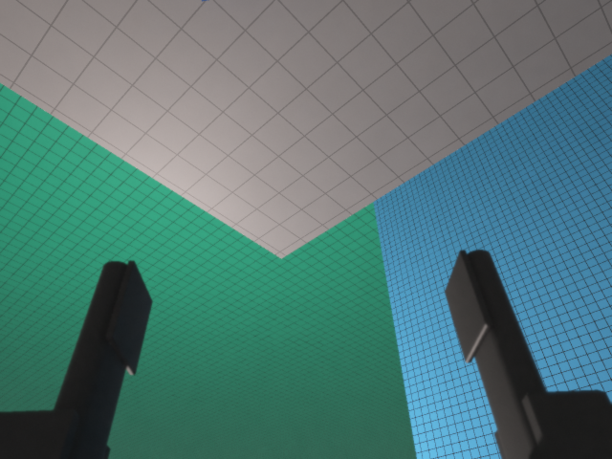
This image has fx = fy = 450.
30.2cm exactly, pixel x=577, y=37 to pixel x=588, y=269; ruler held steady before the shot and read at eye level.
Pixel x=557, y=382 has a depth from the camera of 50.1cm.
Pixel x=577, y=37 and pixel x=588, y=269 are 30.2cm apart.
